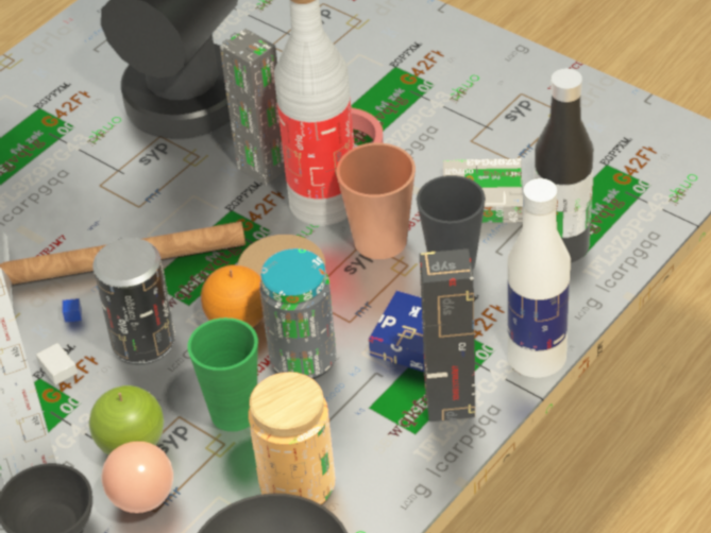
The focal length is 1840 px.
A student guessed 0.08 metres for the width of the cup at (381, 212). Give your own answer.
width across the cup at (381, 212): 0.07 metres
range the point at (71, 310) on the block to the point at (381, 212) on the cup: 0.34 metres
